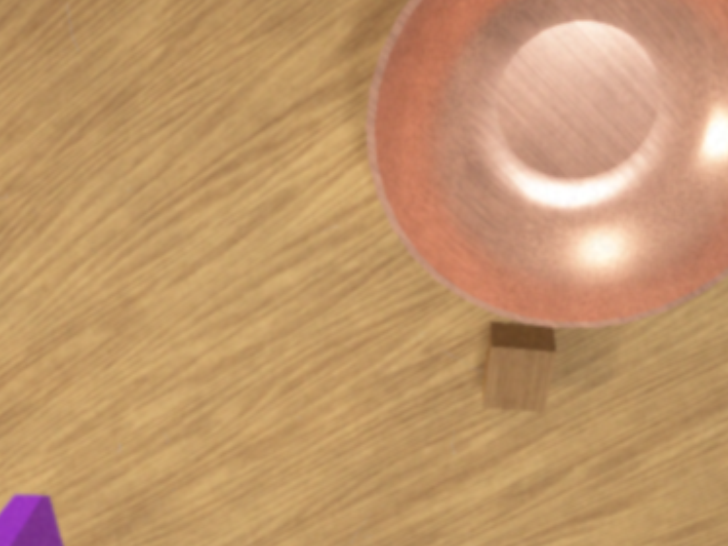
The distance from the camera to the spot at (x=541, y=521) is 0.452 m.
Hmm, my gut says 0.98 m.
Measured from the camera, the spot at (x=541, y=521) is 0.452 m away.
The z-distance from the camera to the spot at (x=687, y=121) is 0.326 m.
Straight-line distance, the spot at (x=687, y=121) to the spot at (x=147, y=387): 0.286 m.
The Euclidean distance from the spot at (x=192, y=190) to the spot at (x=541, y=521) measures 0.256 m.
